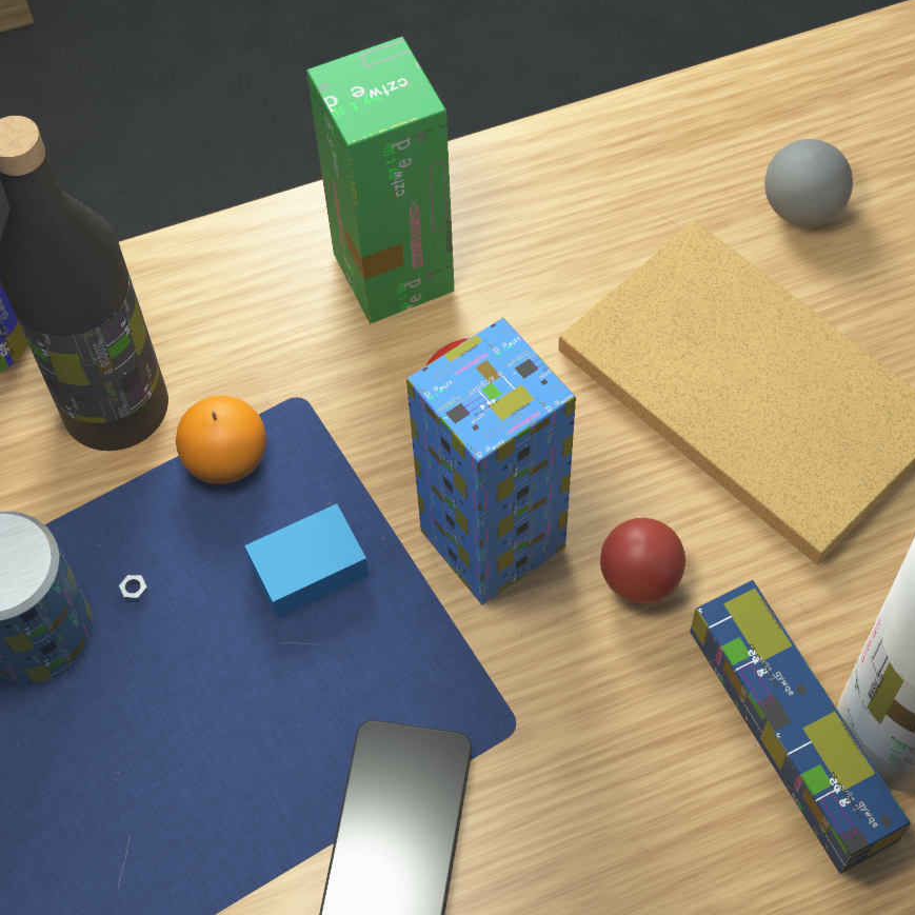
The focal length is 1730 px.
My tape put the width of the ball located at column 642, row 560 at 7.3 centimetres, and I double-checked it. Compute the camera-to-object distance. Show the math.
Physical span ≈ 7.3 cm (given)
Edges: (600, 560), (684, 560)
Span in the image = 684 - 600 = 84 px
Depth = focal length * physical span / span in the image = 1730 * 7.3 / 84 = 150.3 cm
